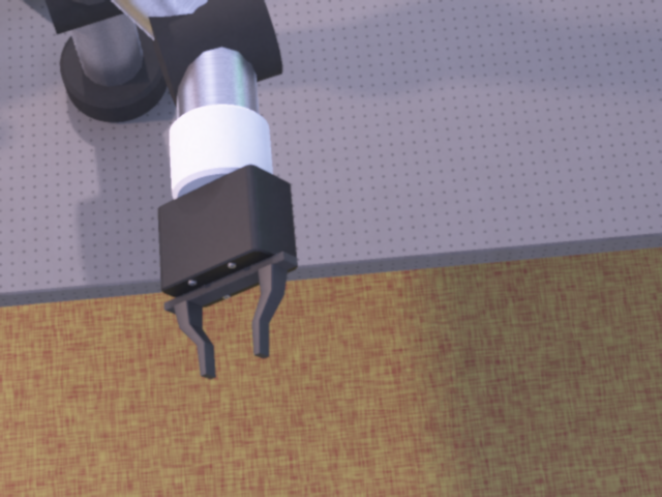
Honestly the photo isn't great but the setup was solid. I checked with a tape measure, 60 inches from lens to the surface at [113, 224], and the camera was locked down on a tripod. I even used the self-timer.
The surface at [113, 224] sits 60 inches from the camera.
